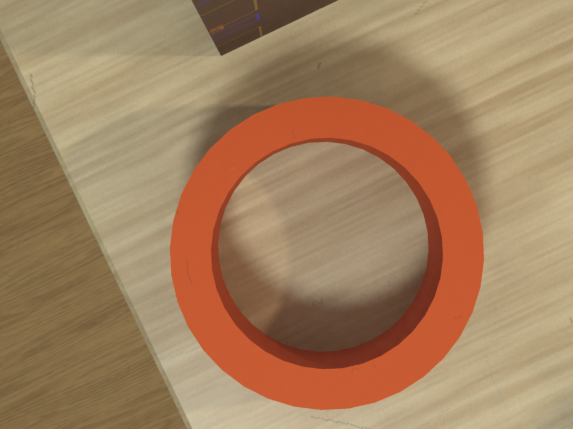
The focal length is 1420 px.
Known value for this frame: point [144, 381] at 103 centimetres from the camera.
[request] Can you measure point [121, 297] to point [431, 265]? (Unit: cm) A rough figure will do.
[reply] 65 centimetres
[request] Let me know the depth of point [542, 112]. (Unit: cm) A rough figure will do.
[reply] 41 centimetres
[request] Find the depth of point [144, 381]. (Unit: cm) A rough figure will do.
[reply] 103 centimetres
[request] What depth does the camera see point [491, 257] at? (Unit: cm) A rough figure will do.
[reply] 41 centimetres
